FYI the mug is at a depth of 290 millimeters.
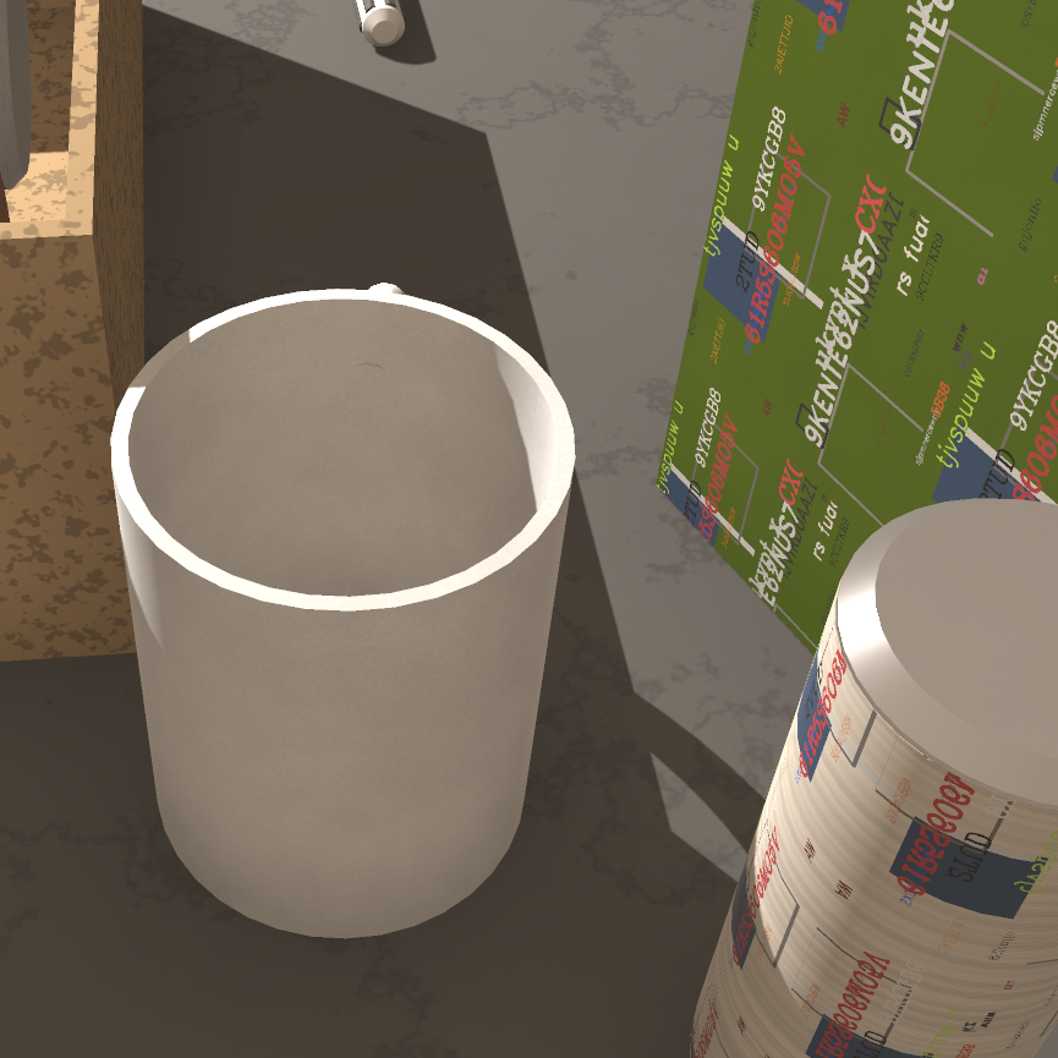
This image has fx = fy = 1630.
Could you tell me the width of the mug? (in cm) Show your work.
Depth = 29.0 cm (your figure)
Endpoints: (136, 641), (555, 583)
Size in pixels = √((555 - 136)² + (641 - 583)²) = 423 px
Actual size = depth × size in pixels / focal length = 29.0 × 423 / 1630 = 7.5 cm
